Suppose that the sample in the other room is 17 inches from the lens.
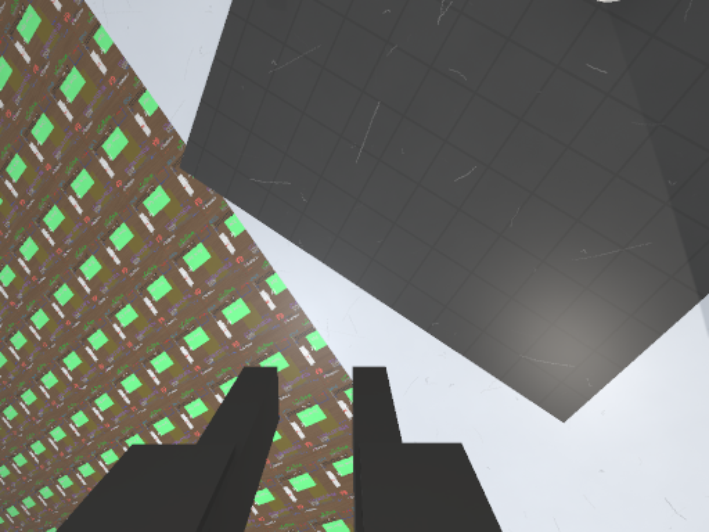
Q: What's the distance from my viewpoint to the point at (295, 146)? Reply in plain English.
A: 12.1 inches, roughly.
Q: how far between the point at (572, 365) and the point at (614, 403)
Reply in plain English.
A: Looks like 1.8 inches.
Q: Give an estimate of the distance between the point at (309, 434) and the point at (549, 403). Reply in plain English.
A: ~41.6 inches
